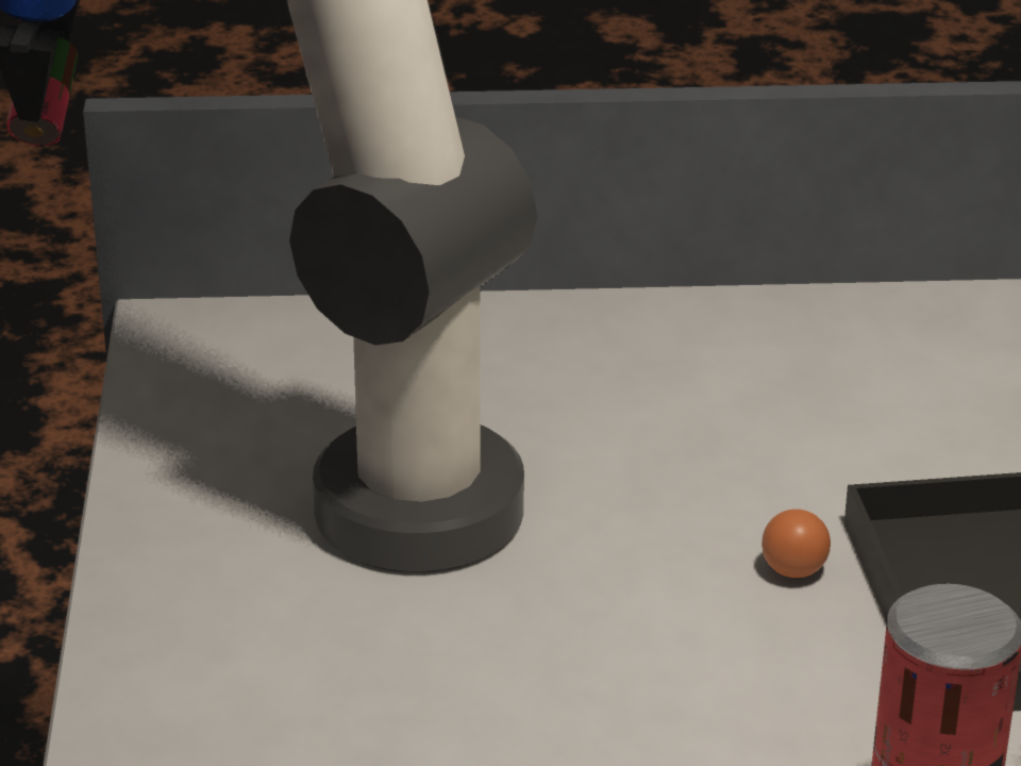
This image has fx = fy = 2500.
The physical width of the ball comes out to 4 centimetres.
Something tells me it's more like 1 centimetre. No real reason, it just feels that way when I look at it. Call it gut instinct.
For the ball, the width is 4 centimetres.
